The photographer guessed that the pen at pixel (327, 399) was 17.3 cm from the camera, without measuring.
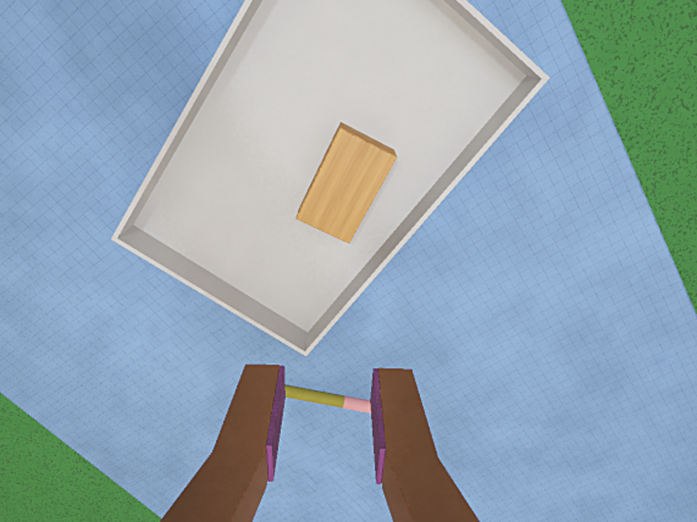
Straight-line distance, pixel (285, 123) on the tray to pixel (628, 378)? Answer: 36.2 cm
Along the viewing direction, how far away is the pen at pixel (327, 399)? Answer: 41.2 cm
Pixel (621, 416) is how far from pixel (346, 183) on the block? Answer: 34.1 cm
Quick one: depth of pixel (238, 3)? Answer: 29.1 cm
